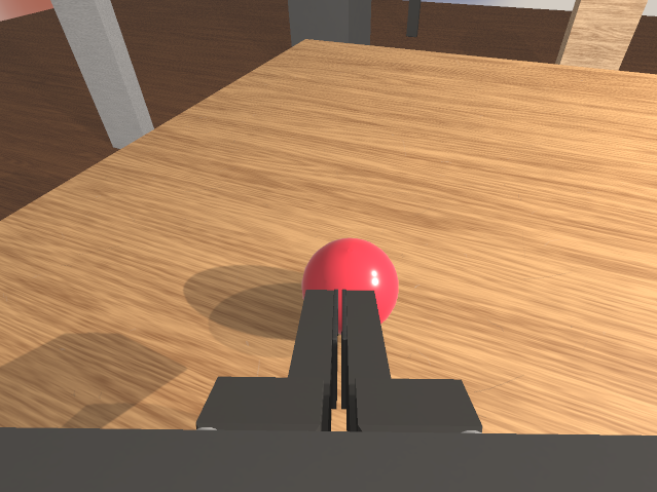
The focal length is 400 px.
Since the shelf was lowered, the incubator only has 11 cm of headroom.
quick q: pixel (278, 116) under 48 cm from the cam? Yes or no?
Yes
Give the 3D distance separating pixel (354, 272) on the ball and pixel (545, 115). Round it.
About 27 cm
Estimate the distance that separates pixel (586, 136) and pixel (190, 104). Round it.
About 225 cm
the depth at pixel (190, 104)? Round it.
About 222 cm
